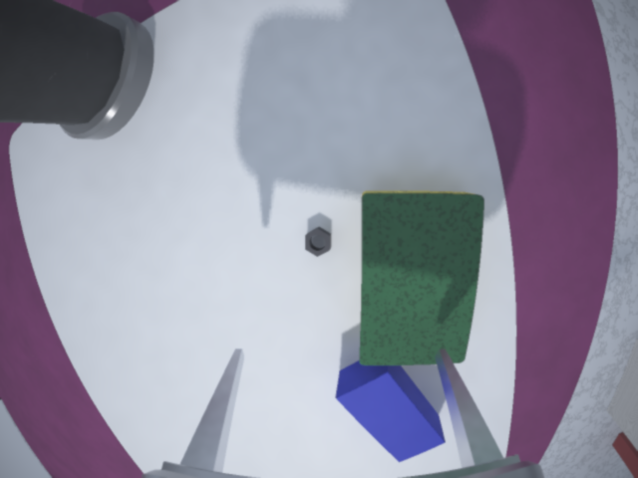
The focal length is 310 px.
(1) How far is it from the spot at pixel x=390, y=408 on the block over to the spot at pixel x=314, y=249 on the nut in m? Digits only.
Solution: 0.097
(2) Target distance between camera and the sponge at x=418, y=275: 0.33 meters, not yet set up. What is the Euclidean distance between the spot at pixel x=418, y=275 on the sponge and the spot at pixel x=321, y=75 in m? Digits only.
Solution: 0.11
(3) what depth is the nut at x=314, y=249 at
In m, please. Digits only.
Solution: 0.159
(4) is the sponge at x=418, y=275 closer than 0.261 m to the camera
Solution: Yes.
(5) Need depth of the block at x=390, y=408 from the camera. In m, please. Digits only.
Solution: 0.149
